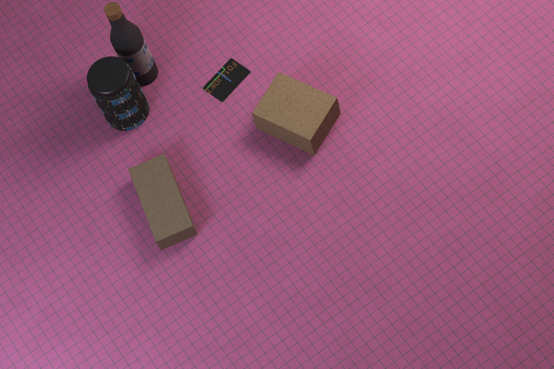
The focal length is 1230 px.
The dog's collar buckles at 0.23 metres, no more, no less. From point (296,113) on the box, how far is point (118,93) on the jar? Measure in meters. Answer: 0.33 metres
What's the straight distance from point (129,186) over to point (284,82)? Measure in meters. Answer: 0.35 metres
